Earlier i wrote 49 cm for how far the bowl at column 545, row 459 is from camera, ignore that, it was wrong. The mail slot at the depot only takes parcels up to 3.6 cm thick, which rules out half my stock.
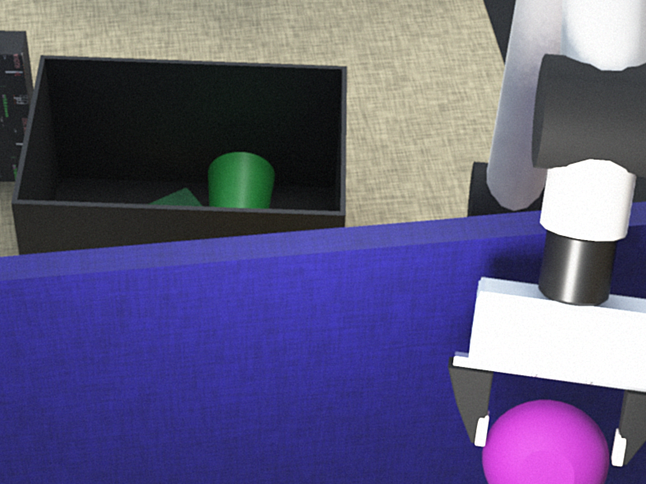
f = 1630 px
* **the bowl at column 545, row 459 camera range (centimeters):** 102.9
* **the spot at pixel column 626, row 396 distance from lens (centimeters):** 101.7
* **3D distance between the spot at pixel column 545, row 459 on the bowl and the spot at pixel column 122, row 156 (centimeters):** 77.7
